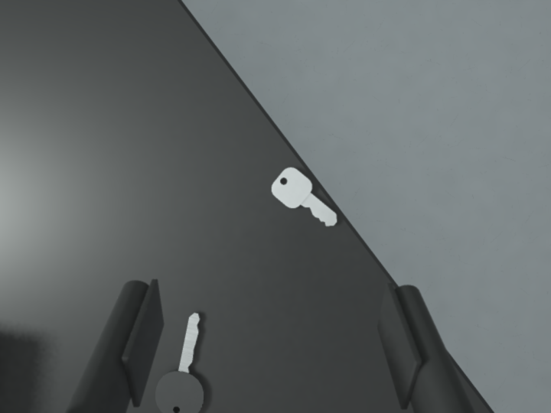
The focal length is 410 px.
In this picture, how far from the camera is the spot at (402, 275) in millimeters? I'd estimate 873 mm.
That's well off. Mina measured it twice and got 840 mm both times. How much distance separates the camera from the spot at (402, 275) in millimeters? That's 840 mm.
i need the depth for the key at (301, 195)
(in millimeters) That's 214 mm.
